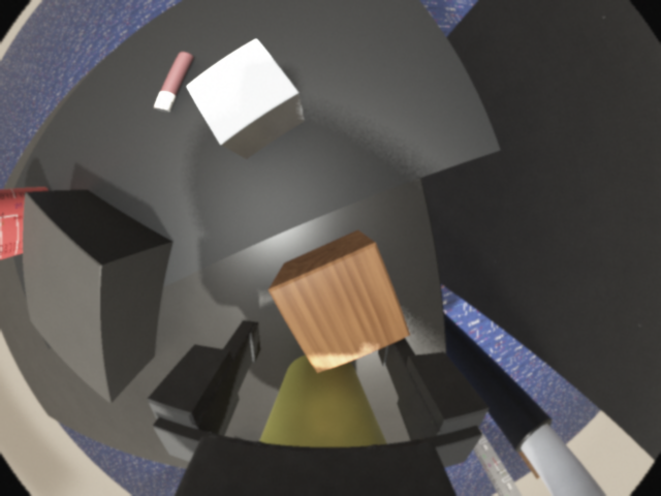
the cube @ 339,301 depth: 0.115 m
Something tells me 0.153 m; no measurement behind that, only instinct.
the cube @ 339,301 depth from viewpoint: 0.115 m
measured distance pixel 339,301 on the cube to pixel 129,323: 0.151 m
